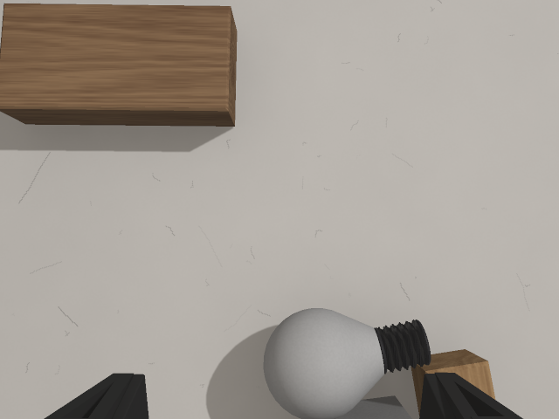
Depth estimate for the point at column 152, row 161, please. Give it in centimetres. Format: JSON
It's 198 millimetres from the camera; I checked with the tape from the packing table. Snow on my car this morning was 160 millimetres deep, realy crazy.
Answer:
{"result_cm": 19.8}
